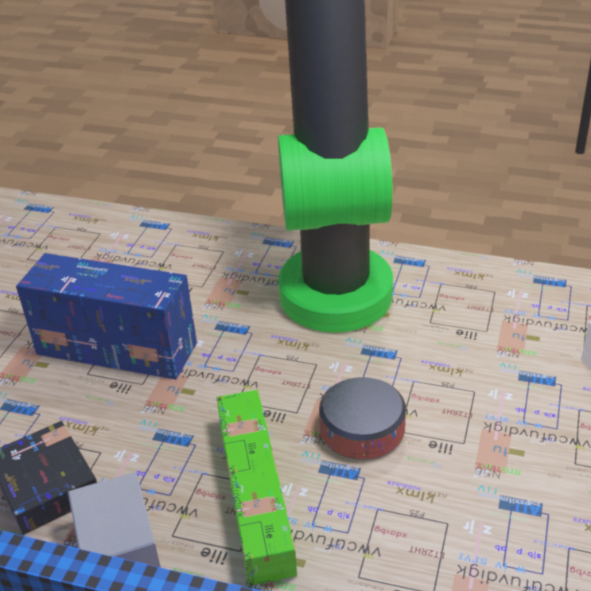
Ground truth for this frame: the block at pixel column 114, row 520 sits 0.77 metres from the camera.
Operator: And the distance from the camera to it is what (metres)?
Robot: 0.77 metres.
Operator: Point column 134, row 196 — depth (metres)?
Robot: Approximately 2.539 metres.
